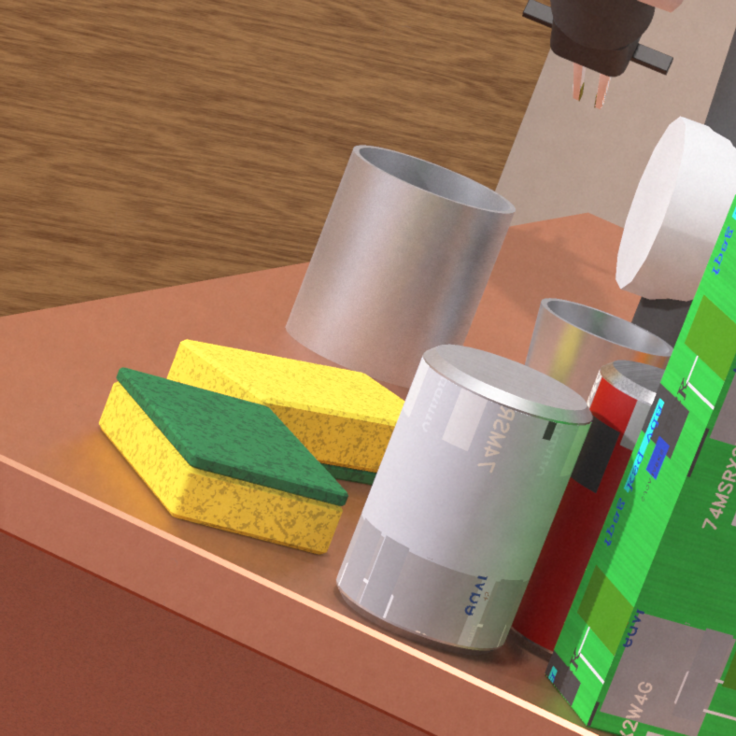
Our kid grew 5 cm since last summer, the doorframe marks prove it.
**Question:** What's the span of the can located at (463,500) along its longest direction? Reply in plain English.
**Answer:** It measures roughly 12 cm.

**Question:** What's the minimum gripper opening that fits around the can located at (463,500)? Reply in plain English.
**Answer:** That'd be about 7 cm.

